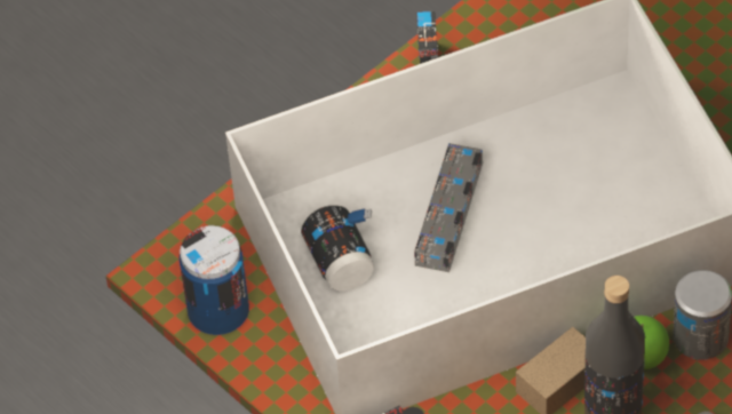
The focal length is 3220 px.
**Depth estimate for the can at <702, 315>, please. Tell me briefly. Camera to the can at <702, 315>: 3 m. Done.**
3 m.

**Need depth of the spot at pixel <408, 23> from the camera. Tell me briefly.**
4.2 m from the camera.

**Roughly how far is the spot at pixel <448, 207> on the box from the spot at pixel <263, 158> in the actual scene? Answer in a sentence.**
I get 0.2 m.

